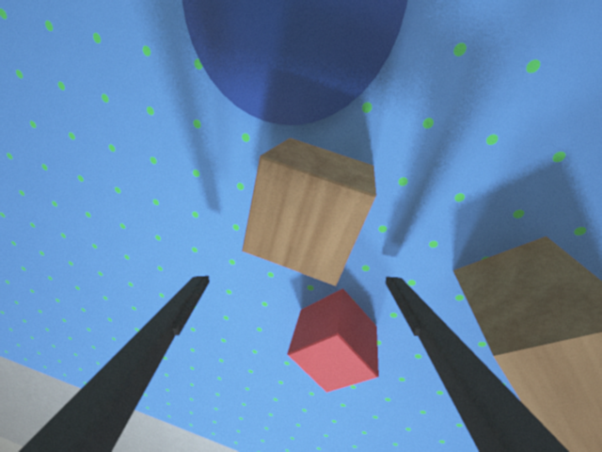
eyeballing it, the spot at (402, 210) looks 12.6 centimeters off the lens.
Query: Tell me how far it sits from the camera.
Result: The spot at (402, 210) sits about 14.4 centimeters away.
